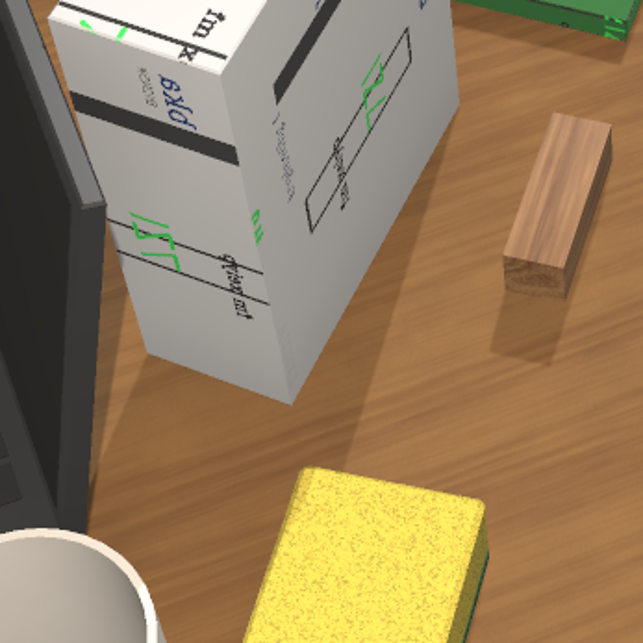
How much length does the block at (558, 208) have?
0.074 metres

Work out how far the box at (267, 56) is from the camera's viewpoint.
0.81 metres

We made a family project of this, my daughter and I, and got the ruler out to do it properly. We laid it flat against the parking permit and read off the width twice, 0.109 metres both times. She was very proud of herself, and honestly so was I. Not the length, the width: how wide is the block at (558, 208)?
0.027 metres

